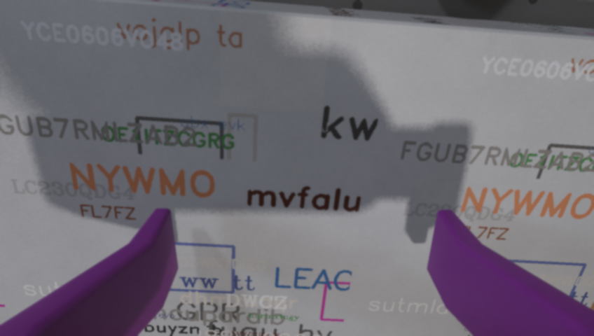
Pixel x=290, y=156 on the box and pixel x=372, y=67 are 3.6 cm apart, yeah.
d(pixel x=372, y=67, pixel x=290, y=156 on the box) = 3.6 cm
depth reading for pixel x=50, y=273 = 14.5 cm
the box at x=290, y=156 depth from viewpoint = 12.7 cm
